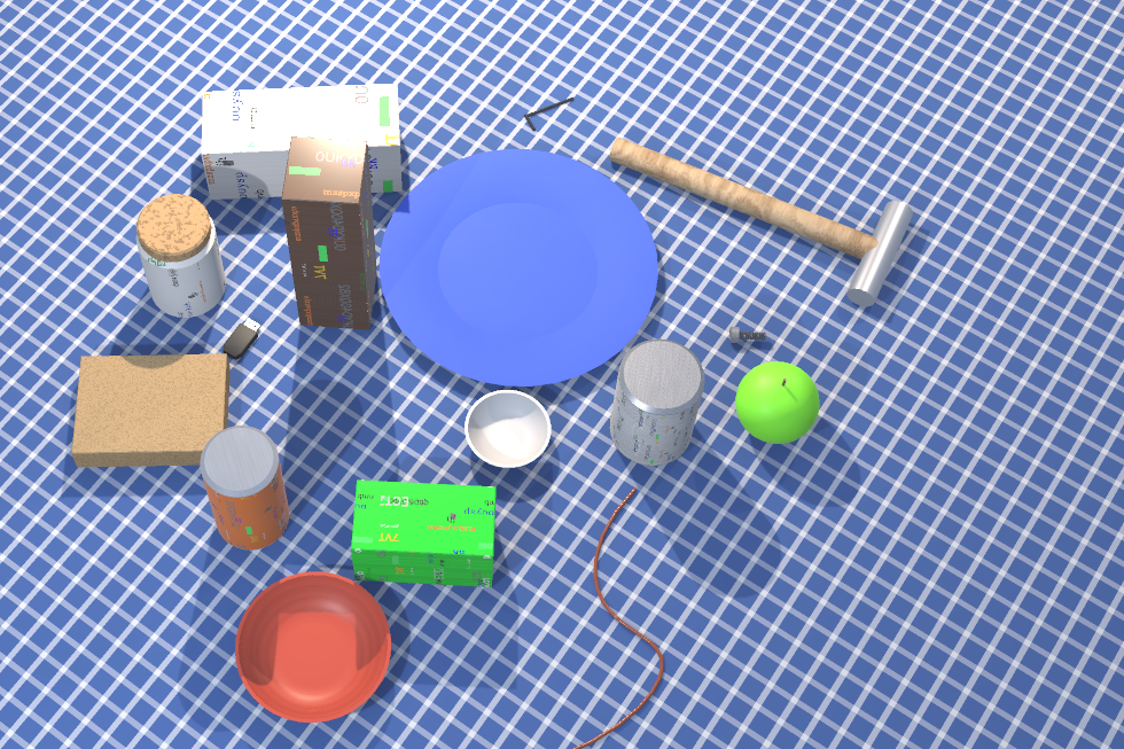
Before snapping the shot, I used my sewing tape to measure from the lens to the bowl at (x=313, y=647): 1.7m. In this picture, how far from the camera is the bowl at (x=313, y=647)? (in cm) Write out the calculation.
Depth = 170.0 cm (your figure)
There's nothing to calculate: the depth is 170.0 cm.
